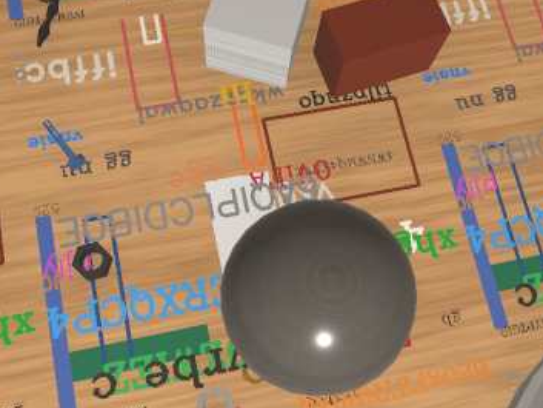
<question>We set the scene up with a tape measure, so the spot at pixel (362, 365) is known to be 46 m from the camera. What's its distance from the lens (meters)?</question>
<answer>46 m can't be right. It looks like about 0.19 m.</answer>
